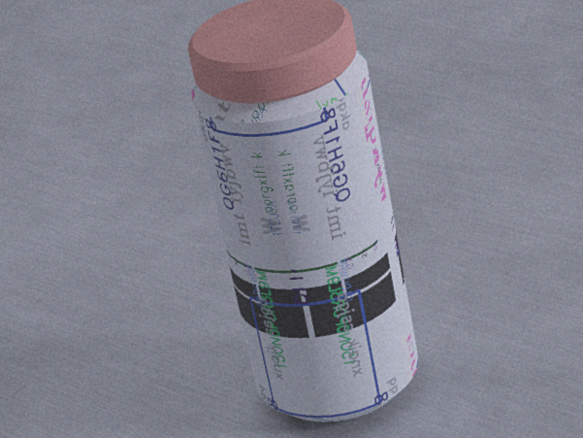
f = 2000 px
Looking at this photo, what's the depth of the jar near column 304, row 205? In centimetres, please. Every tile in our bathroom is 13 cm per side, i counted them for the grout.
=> 68 cm
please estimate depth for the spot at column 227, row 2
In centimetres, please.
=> 108 cm
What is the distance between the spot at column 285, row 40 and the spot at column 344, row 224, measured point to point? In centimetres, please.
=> 7 cm
